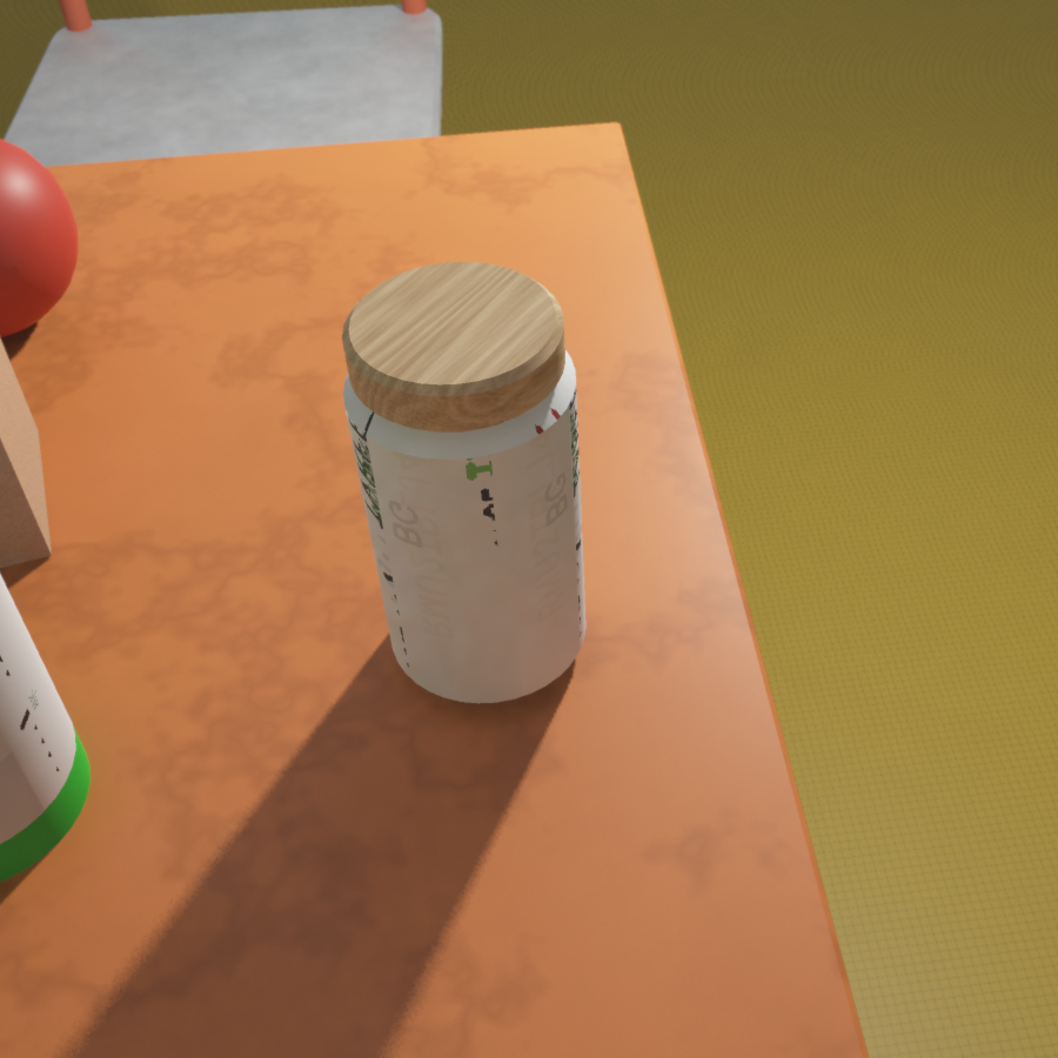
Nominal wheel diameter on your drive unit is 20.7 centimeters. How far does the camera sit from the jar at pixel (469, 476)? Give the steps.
True span: about 5.8 cm
Edges: (361, 487), (578, 478)
Span in the image = sqrt((578 - 361)^2 + (487 - 478)^2) = 217 px
Focal length: about 1350 px
Distance = focal length * true span / span in the image = 1350 * 5.8 / 217 = 36.1 cm
